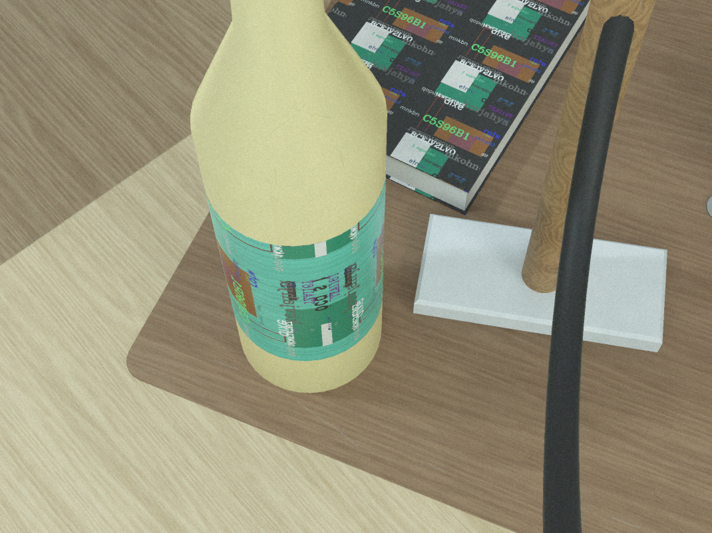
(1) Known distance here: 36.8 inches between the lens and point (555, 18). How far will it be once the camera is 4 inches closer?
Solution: 32.8 inches.
